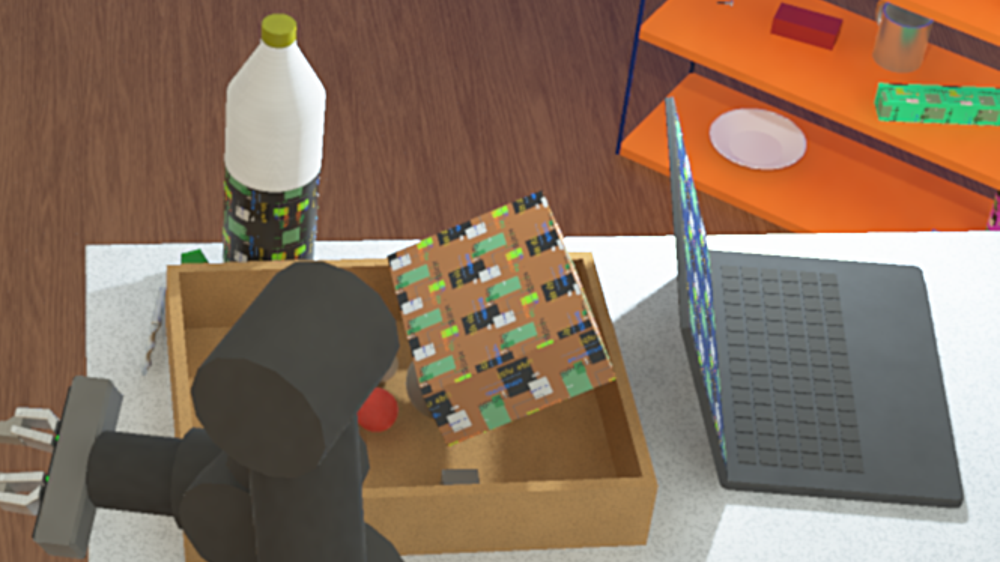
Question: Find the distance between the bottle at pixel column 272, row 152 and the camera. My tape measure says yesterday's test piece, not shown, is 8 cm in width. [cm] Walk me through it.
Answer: Physical size ≈ 8.5 cm
Edge pixels: (225, 137), (320, 140)
Apparent size = √((320 − 225)² + (140 − 137)²) = 95 px
Focal length ≈ 2470 px
Distance from the camera = focal length × physical size ÷ apparent size = 2470 × 8.5 ÷ 95 = 221.0 cm
